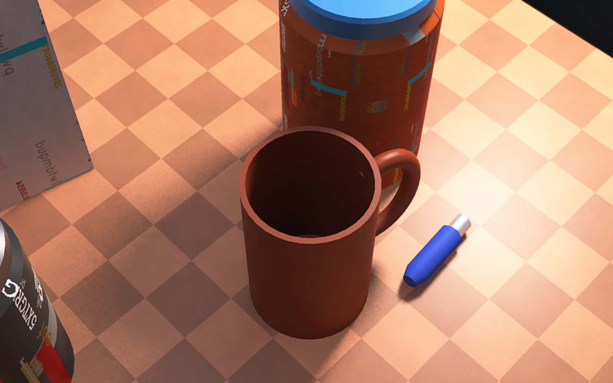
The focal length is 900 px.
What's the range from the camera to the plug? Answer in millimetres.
Around 515 millimetres.

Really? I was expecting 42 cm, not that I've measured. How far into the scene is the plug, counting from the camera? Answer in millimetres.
Depth: 515 millimetres.

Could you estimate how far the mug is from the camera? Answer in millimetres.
Its depth is about 505 millimetres.

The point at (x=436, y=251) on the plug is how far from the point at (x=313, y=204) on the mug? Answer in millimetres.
Roughly 76 millimetres.

